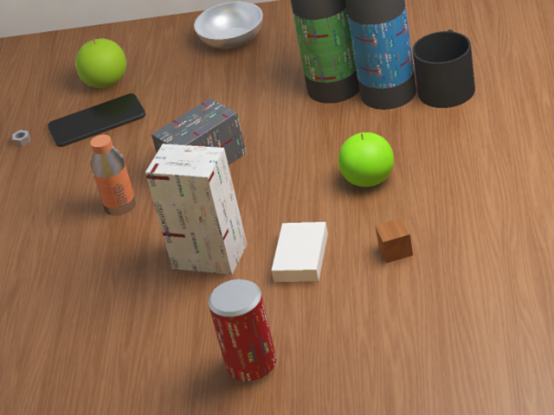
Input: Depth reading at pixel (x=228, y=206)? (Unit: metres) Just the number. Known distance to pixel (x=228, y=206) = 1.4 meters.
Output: 1.4
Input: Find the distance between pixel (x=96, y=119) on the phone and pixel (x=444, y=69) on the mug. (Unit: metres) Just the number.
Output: 0.41
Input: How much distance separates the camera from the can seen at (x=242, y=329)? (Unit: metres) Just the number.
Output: 1.26
